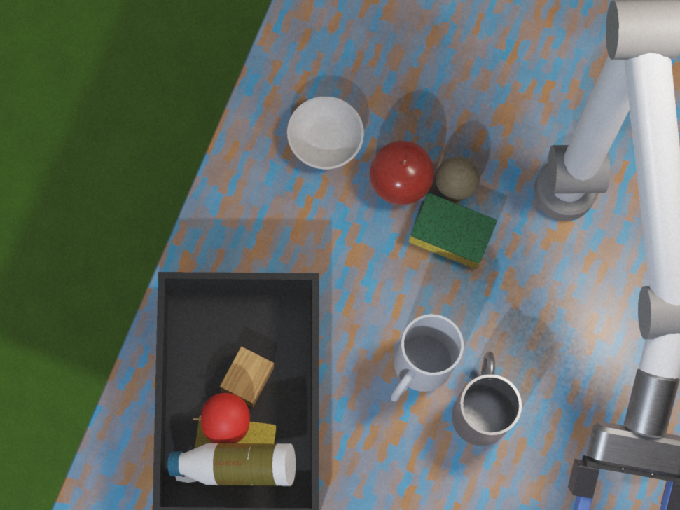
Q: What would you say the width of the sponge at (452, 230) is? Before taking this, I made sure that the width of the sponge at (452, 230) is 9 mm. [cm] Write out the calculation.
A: 9 mm can't be right, so I'll go by the picture.
Depth ≈ 199.0 cm
Endpoints: (418, 217), (487, 244)
Span in the image = √((487 − 418)² + (244 − 217)²) = 74 px
Focal length ≈ 1560 px
Real span = depth × span in the image / focal length = 199.0 × 74 / 1560 = 9.4 cm
